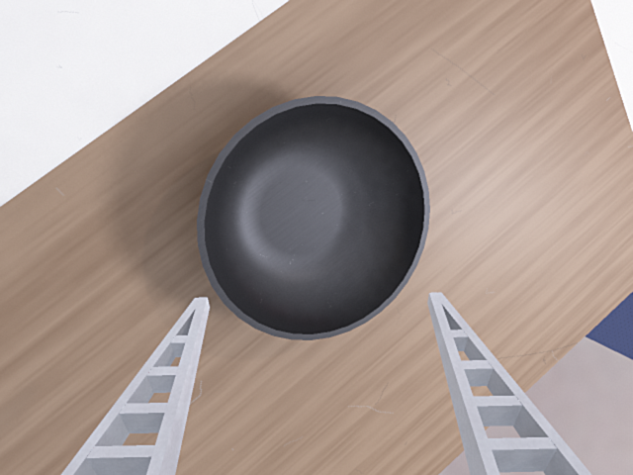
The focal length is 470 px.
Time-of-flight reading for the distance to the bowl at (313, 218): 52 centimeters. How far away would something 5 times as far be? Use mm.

2600

